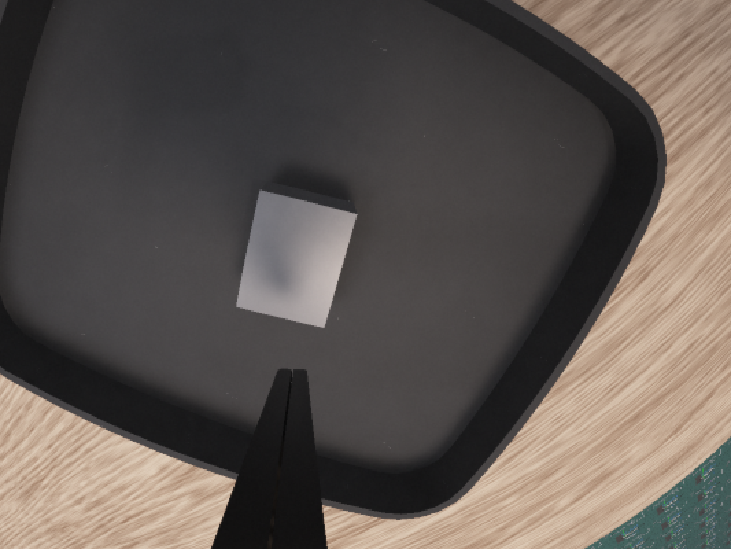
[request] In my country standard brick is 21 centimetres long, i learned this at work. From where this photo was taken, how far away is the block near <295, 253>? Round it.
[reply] Around 16 centimetres.
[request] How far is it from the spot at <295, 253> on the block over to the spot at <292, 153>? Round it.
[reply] Close to 4 centimetres.
